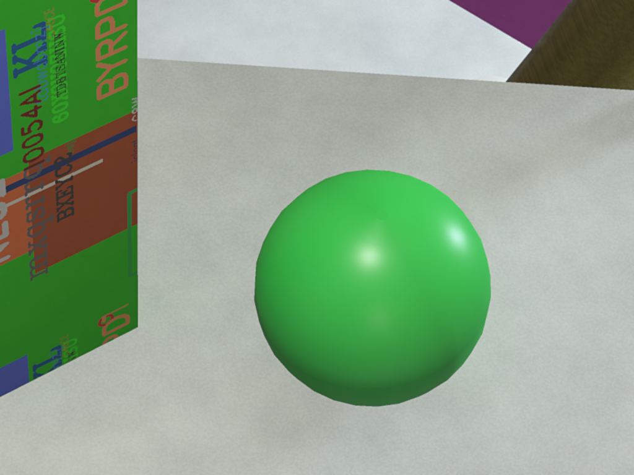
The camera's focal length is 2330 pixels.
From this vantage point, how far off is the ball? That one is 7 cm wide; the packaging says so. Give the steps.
Real size = 7.0 cm (as stated)
Edges: (288, 371), (456, 204)
Apparent size = sqrt((456 - 288)**2 + (371 - 204)**2) = 237 px
Distance = focal length * real size / apparent size = 2330 * 7.0 / 237 = 68.8 cm
